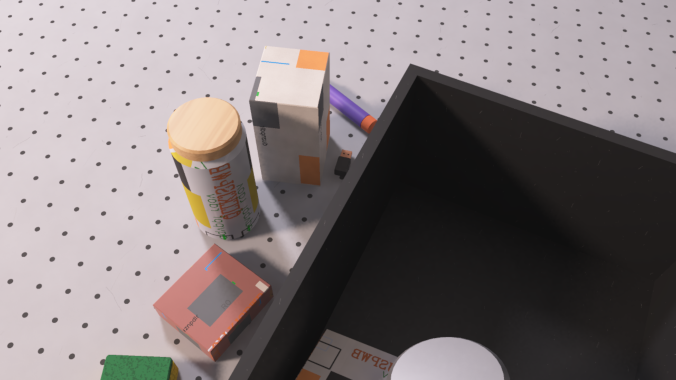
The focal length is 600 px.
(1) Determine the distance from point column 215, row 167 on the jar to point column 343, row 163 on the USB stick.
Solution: Approximately 19.2 cm
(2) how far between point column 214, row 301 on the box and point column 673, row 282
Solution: Approximately 42.5 cm
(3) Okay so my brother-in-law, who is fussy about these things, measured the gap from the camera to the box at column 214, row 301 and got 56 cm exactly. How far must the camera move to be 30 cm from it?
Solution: 26 cm
